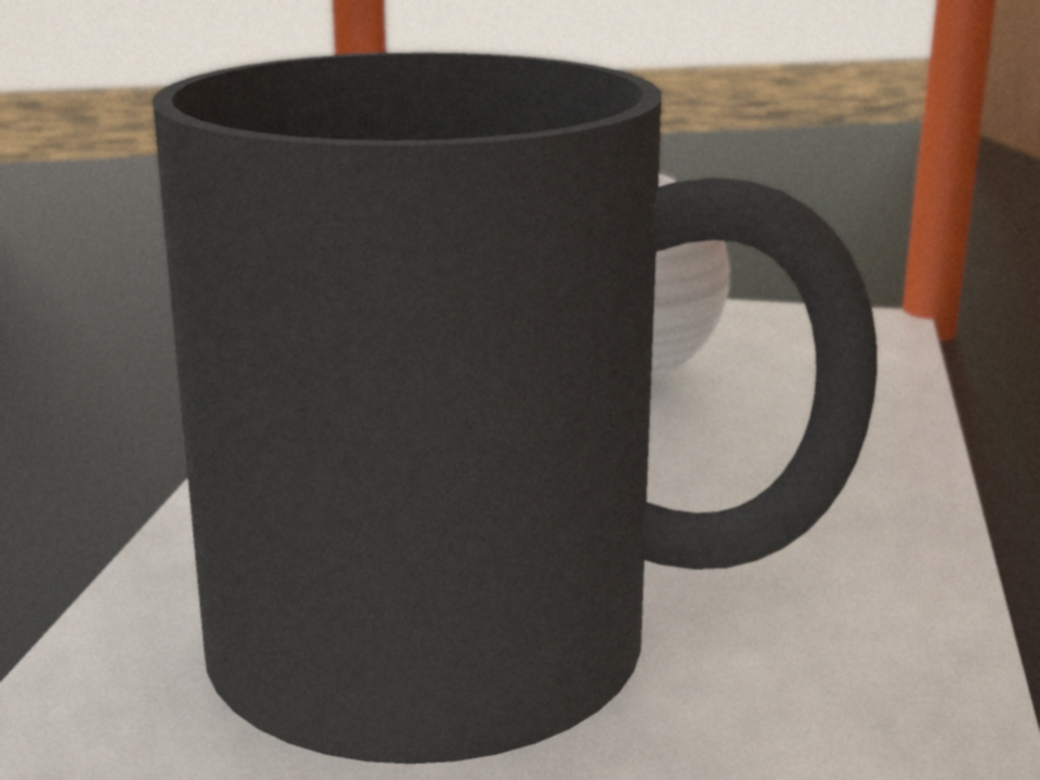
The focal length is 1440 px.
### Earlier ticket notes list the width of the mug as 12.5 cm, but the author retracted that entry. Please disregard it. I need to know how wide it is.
approx. 11.2 cm

